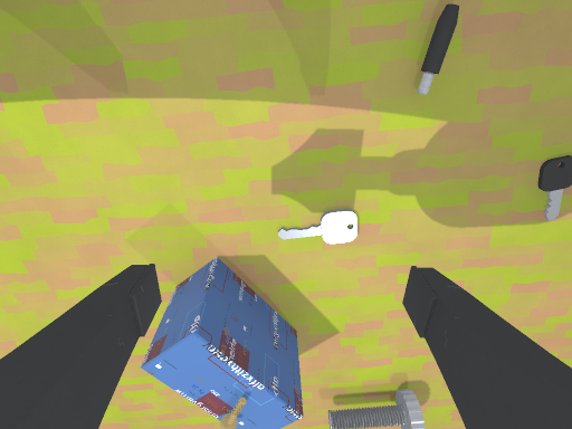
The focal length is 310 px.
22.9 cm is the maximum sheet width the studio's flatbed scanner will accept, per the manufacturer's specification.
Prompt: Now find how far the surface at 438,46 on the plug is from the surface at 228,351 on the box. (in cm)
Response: 19.1 cm

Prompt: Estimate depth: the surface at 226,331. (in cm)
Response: 17.6 cm

